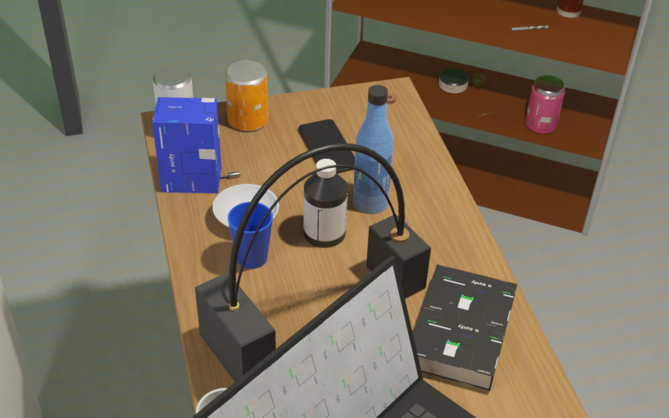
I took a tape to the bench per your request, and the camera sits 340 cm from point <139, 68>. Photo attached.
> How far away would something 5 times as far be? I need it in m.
17 meters.
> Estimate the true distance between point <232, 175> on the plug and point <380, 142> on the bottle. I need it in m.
~0.29 meters.
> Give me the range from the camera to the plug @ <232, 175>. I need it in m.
~1.69 meters.
